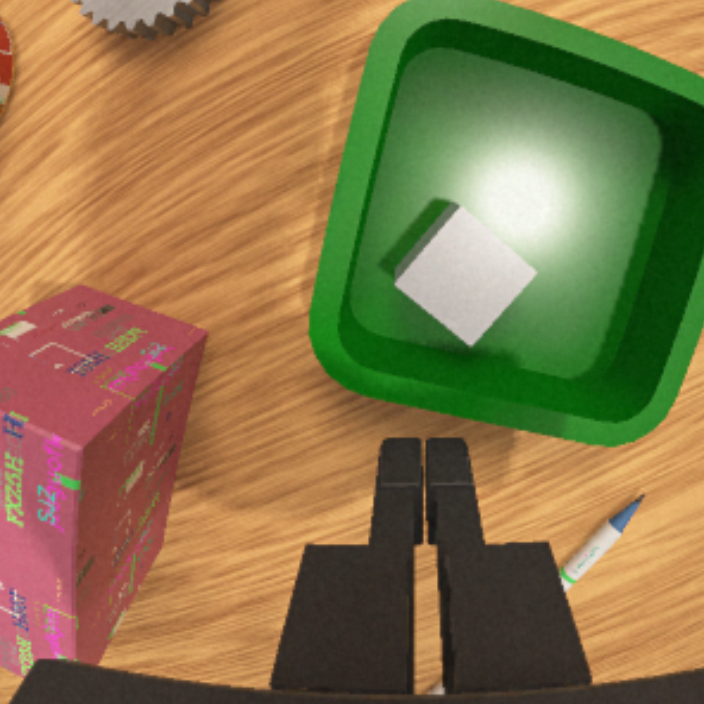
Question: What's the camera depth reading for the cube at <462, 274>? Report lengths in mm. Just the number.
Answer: 130

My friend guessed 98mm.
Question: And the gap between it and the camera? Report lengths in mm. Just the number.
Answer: 130

